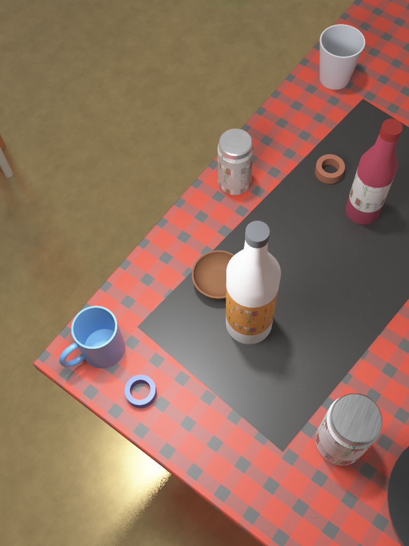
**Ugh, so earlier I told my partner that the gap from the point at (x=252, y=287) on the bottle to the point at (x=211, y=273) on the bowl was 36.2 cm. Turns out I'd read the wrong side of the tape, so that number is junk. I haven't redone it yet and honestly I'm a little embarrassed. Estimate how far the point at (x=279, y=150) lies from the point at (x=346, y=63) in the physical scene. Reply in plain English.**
About 20 cm, straight-line.

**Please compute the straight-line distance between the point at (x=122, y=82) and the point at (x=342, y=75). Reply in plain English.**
It comes to 140.7 cm.

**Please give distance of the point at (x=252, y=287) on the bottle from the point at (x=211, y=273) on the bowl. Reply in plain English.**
Approximately 23.8 cm.

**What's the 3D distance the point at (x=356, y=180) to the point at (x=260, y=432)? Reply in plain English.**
approx 43.5 cm

